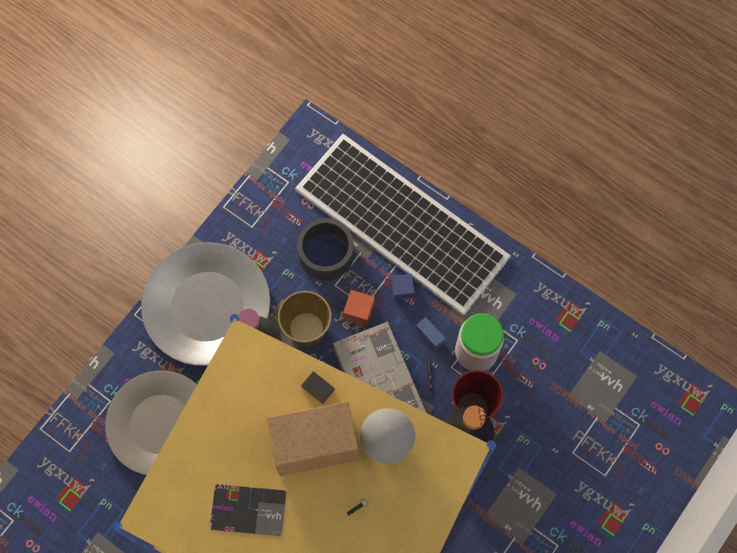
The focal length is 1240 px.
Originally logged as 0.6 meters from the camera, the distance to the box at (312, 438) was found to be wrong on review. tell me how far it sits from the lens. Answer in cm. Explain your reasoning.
Actual size ≈ 9.6 cm
Opposite edges: (272, 447), (354, 430)
Size in pixels = √((354 − 272)² + (447 − 430)²) = 84 px
Depth = focal length × actual size / size in pixels = 1240 × 9.6 / 84 = 141.7 cm
